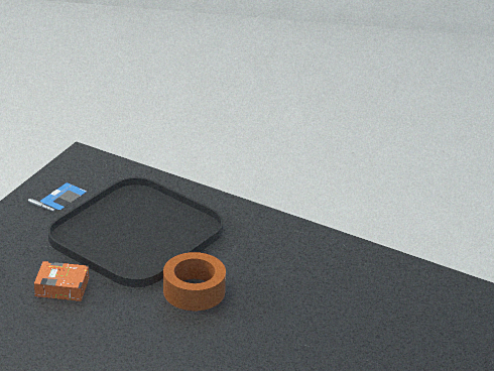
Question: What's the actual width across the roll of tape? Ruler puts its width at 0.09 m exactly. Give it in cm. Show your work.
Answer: Real size = 9.0 cm (as stated)
So the width is 9.0 cm.
